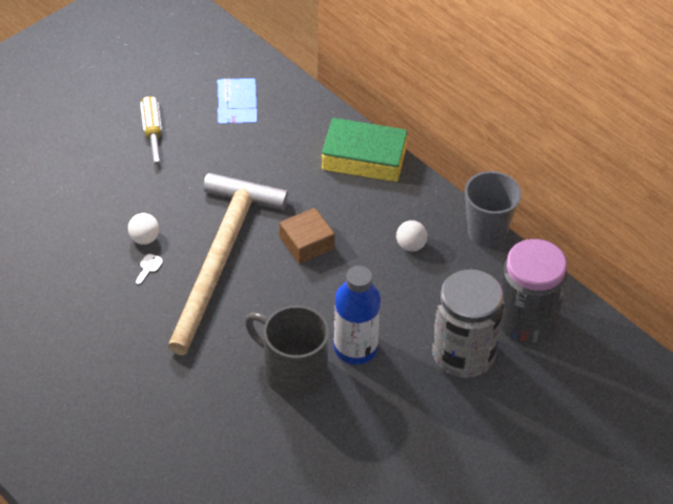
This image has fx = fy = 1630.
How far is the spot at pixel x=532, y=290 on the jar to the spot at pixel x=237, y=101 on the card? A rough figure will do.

0.6 metres

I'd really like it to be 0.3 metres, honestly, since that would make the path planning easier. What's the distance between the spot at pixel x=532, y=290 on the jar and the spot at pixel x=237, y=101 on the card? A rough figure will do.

0.6 metres

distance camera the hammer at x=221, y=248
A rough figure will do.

2.1 metres

